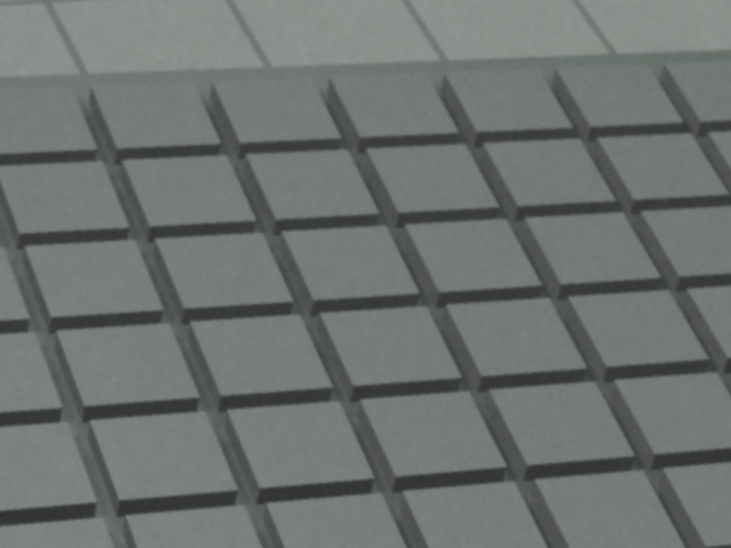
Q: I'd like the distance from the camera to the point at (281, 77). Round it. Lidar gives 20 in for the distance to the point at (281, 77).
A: That's 20 in.
